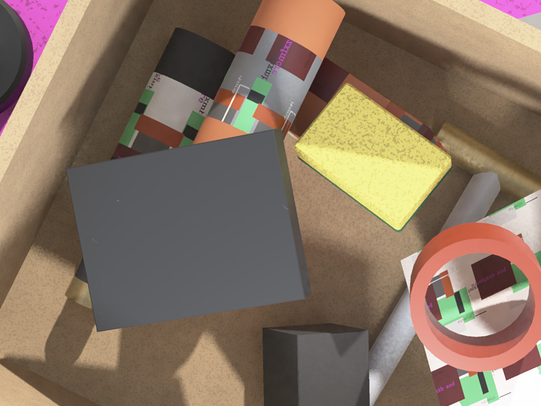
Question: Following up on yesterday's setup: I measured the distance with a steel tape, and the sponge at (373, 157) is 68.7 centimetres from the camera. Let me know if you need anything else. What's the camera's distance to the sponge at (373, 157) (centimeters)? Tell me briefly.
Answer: The range from the camera to the sponge at (373, 157) is 68.7 centimetres.

